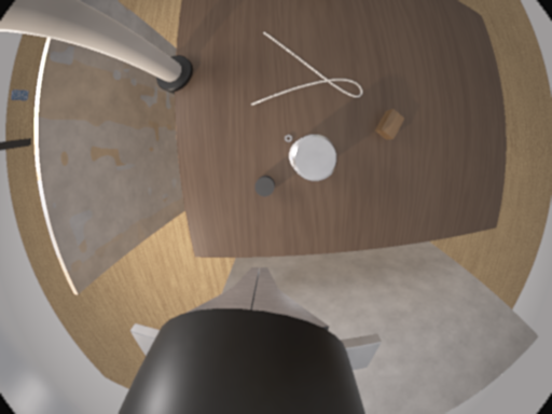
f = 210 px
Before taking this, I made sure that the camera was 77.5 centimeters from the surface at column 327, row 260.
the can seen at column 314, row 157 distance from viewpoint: 27.1 centimeters
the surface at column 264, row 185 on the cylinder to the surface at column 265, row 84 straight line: 18.6 centimeters
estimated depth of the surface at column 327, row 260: 77.5 centimeters
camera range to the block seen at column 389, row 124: 31.2 centimeters
